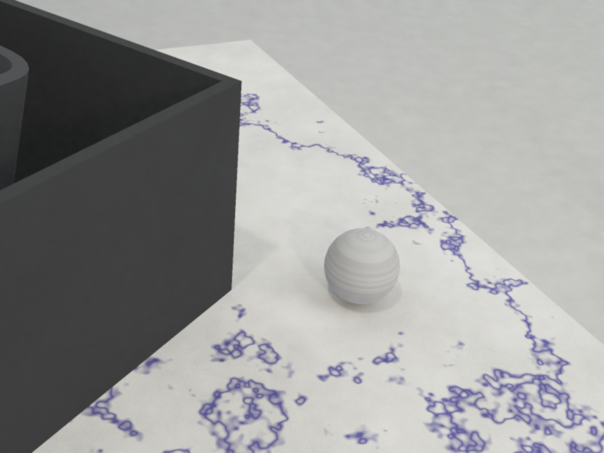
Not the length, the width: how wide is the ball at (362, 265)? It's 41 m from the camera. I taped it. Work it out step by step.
41 m can't be right, so I'll go by the picture.
Distance from the camera ≈ 41.0 cm
Endpoints: (335, 239), (388, 292)
Span in pixels = √((388 - 335)² + (292 - 239)²) = 75 px
Focal length ≈ 800 px
Physical span = distance from the camera · span in pixels / focal length = 41.0 · 75 / 800 = 3.8 cm
